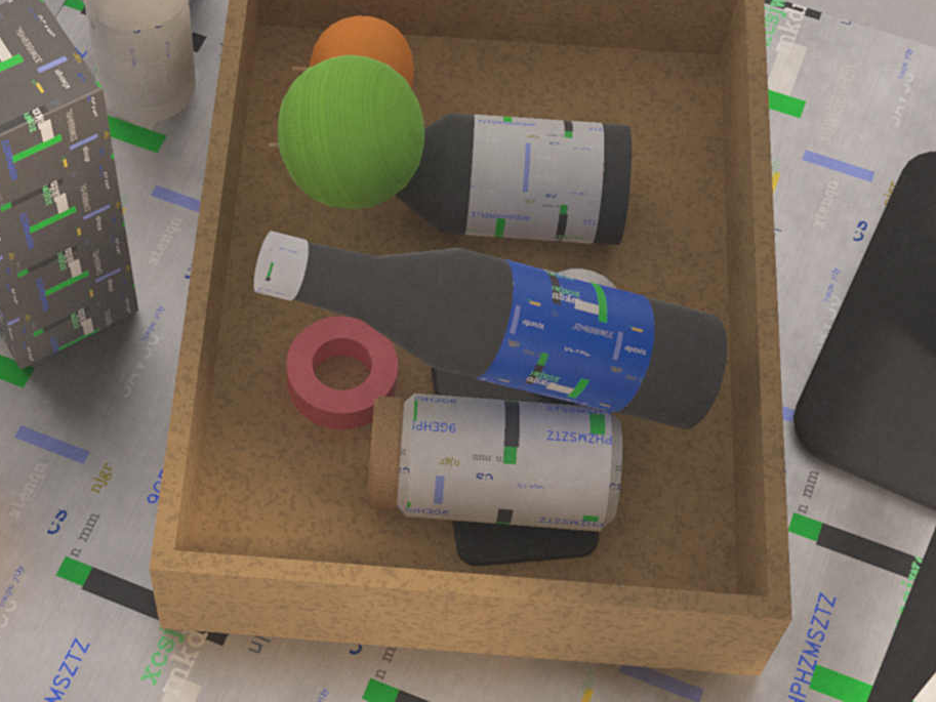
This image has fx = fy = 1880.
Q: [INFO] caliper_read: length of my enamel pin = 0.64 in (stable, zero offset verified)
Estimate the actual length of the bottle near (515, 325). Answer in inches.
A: 9.3 in
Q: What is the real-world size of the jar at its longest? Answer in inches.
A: 4.9 in
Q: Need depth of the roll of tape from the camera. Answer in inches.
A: 39.9 in
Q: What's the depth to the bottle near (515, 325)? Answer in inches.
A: 35.2 in
